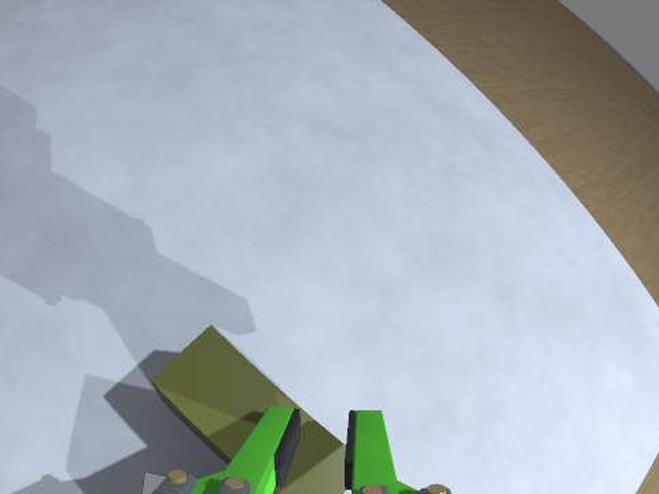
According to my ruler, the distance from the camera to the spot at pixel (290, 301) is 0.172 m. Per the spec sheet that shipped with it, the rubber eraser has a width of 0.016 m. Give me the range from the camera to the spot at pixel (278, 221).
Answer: Roughly 0.191 m.
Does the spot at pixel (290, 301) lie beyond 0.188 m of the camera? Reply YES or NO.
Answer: NO.
